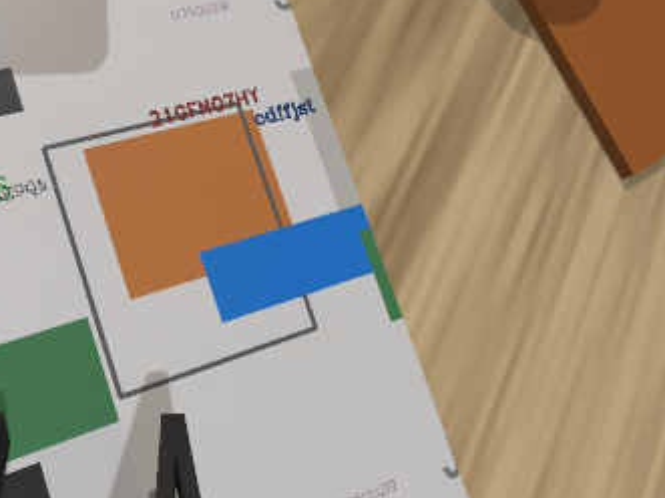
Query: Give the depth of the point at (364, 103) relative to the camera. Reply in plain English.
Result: The camera sees the point at (364, 103) at a depth of 17.9 cm.
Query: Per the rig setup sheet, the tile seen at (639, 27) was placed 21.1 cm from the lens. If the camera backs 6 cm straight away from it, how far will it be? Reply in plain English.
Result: It works out to 27.1 cm.
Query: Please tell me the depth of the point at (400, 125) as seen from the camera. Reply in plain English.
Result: The point at (400, 125) is at a depth of 18.2 cm.
